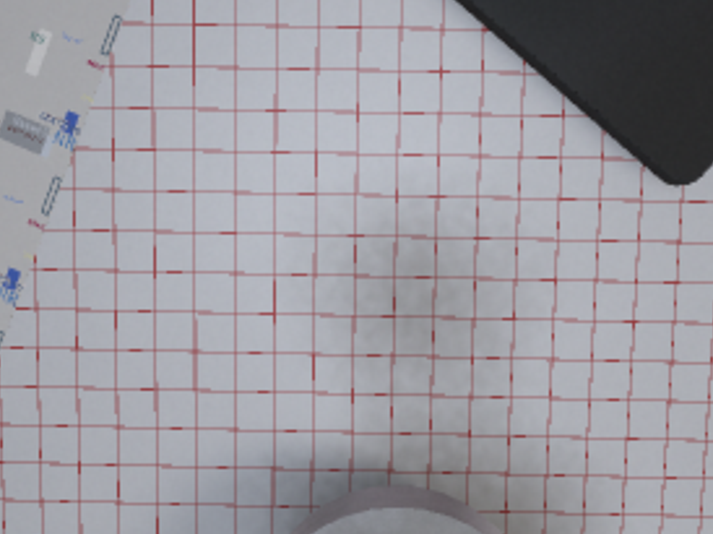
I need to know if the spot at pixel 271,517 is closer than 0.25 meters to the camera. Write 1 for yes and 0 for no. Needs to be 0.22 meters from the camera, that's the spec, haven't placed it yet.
0
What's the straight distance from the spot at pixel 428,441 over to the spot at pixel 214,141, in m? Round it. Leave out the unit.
0.14
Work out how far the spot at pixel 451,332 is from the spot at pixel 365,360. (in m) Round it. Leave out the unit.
0.03
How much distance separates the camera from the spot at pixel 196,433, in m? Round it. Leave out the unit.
0.31
